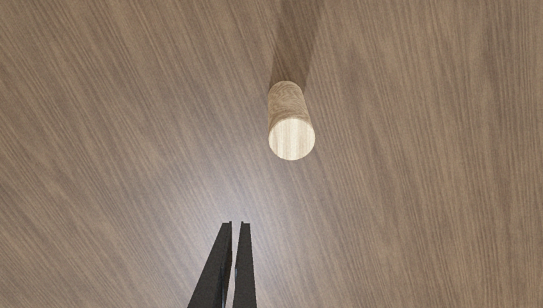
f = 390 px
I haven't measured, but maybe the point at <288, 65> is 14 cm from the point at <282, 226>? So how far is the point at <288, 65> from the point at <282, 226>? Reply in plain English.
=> That's roughly 12 cm.
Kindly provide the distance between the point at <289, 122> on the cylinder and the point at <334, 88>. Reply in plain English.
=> My estimate is 8 cm.
